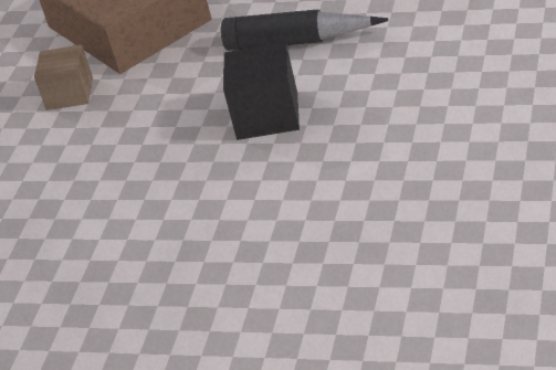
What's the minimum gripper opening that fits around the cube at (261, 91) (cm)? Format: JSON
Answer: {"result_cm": 3.5}
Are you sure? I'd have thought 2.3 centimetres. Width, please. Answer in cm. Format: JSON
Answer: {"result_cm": 3.5}
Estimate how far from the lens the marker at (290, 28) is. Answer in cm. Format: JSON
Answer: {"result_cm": 75.6}
